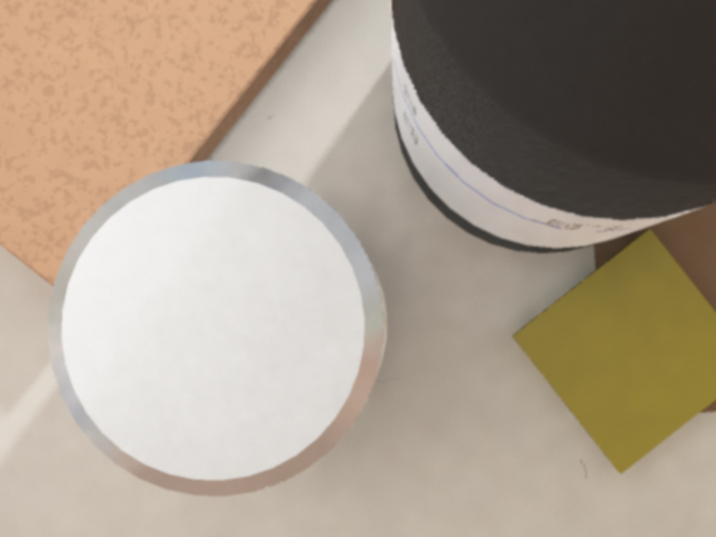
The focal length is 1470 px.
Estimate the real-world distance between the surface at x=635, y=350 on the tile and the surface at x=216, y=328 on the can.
The 3D distance between the surface at x=635, y=350 on the tile and the surface at x=216, y=328 on the can comes to 14.9cm.
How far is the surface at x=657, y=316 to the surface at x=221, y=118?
Straight-line distance, the surface at x=657, y=316 to the surface at x=221, y=118: 13.7cm.
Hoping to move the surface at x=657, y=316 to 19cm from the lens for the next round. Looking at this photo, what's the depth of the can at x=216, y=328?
Measured from the camera, the can at x=216, y=328 is 32.1cm away.
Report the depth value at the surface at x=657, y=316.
The distance from the camera to the surface at x=657, y=316 is 42.1cm.
